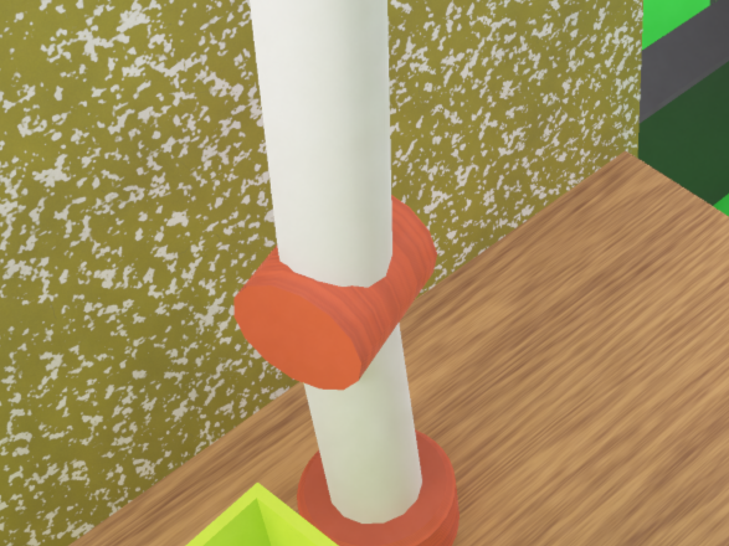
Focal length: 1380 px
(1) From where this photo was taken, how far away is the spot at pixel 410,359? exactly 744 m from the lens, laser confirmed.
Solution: 744 m can't be right. It looks like about 744 millimeters.
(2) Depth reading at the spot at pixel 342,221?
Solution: 489 millimeters
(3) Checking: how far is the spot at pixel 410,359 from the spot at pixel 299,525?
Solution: 270 millimeters
